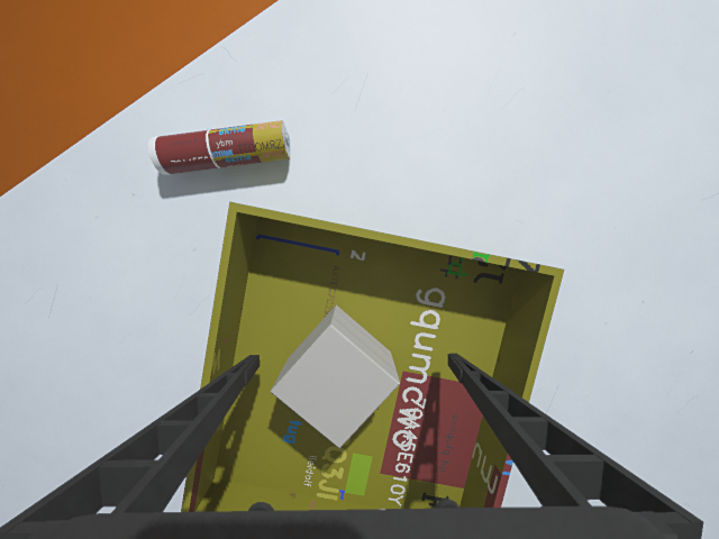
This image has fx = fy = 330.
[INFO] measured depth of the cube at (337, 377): 14.4 centimeters.
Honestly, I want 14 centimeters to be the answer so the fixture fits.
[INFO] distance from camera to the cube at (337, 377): 14.4 centimeters.
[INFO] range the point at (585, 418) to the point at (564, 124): 16.8 centimeters.
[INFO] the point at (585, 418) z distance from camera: 19.4 centimeters.
